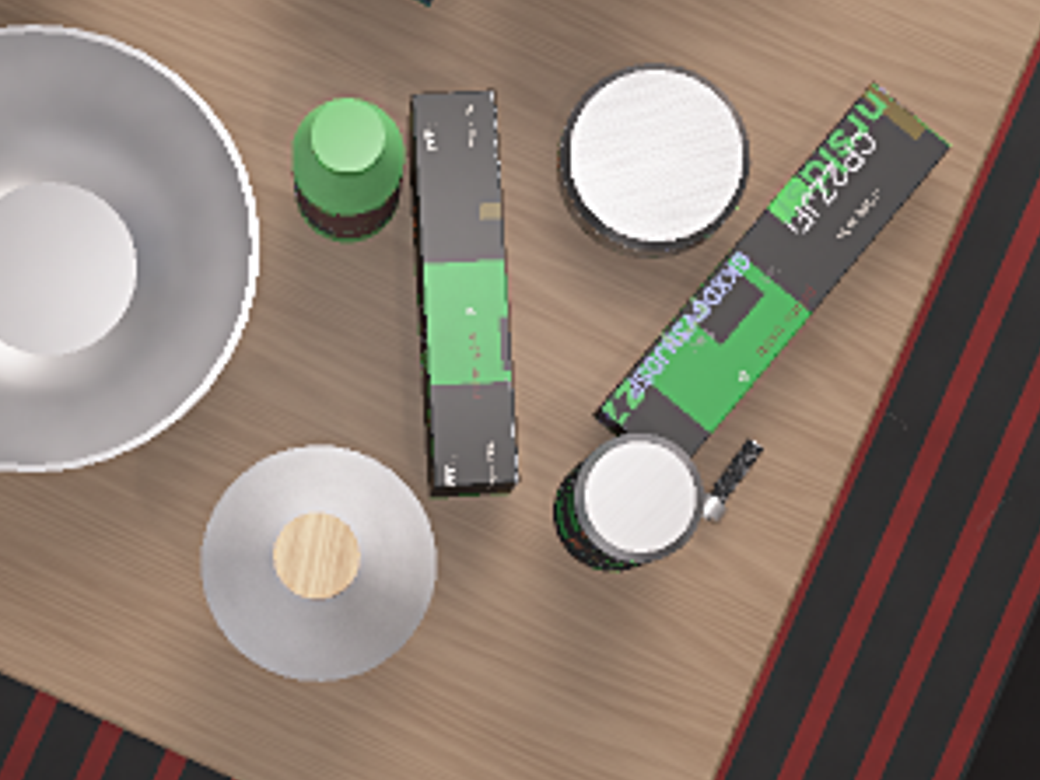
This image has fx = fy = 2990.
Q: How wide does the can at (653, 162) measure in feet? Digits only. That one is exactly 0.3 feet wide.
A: 0.3
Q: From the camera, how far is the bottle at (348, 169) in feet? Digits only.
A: 4.4
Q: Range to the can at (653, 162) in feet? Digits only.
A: 4.7
